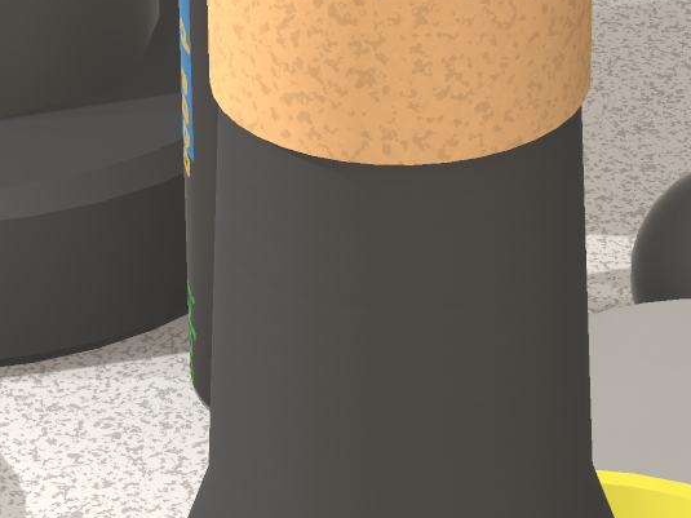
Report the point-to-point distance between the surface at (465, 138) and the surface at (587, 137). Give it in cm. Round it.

~47 centimeters

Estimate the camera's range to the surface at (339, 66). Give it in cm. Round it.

~30 centimeters

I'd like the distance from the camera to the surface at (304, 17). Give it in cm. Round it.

~30 centimeters

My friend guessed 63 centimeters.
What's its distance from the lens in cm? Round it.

~30 centimeters

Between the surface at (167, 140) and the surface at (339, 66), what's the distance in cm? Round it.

~39 centimeters

